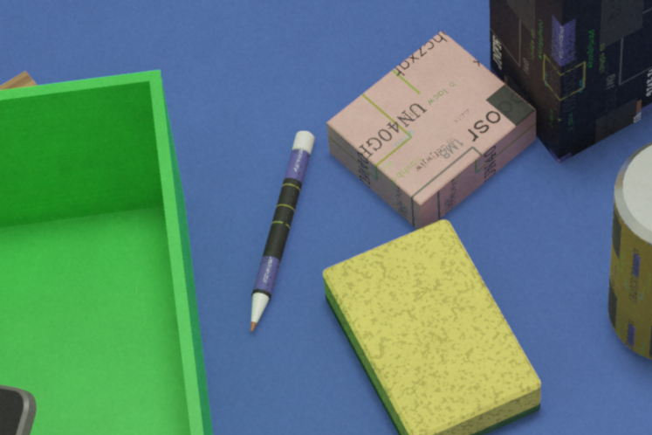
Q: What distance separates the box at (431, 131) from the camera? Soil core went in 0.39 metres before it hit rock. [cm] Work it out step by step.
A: True size ≈ 9.1 cm
Edges: (366, 184), (496, 76)
Size in the image = √((496 − 366)² + (184 − 76)²) = 169 px
Focal length ≈ 2850 px
Depth = focal length × true size / size in the image = 2850 × 9.1 / 169 = 153.5 cm
